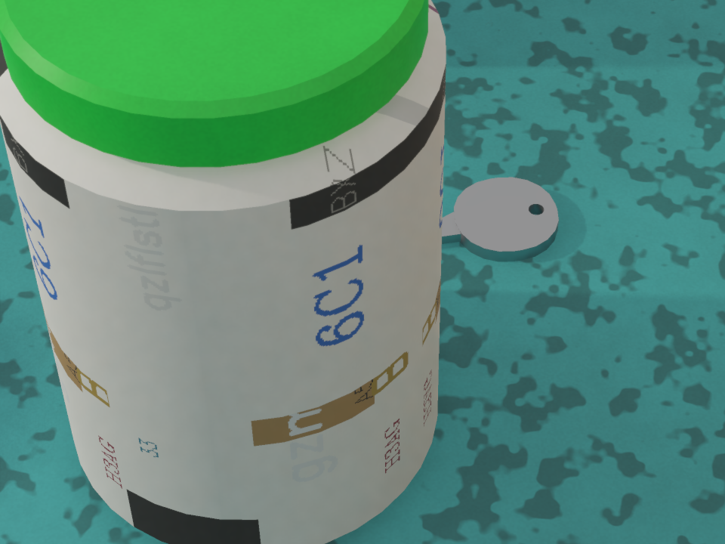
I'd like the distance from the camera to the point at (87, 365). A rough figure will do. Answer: 13 inches
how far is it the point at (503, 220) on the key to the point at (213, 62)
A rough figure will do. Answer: 7 inches
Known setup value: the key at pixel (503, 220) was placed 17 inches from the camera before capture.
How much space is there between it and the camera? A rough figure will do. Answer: 17 inches
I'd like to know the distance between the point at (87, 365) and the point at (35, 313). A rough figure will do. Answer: 4 inches
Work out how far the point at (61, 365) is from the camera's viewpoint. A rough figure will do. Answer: 14 inches
